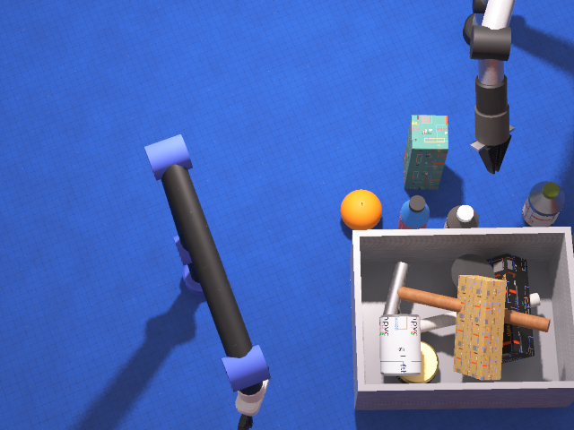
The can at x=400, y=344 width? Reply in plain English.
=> Measured across, the can at x=400, y=344 comes to 0.2 ft.
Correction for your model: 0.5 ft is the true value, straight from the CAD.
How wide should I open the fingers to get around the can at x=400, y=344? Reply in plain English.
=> For the can at x=400, y=344, the width is 0.5 ft.
